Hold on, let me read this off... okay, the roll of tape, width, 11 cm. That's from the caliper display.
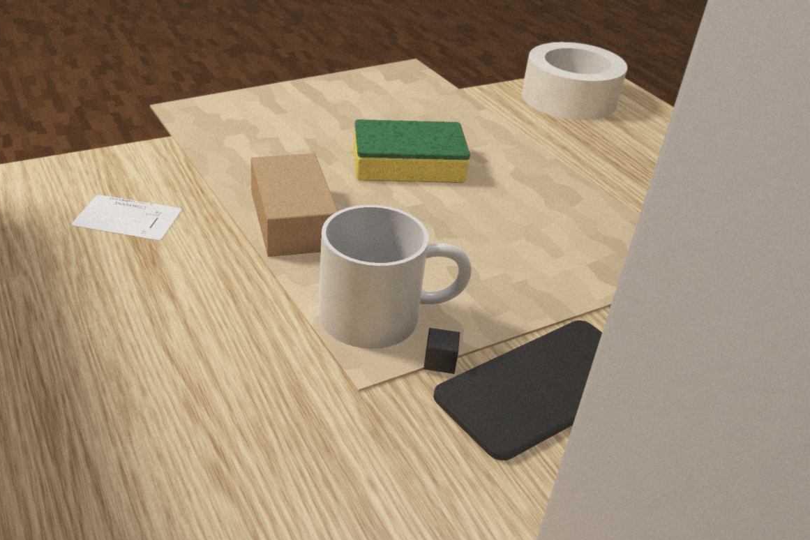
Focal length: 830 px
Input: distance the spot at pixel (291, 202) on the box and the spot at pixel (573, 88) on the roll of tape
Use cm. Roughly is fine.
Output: Around 42 cm
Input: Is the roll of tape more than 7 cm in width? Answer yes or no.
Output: Yes
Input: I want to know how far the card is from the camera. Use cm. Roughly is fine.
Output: Around 78 cm
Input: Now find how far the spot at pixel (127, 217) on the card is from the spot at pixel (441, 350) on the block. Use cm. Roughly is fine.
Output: Around 34 cm
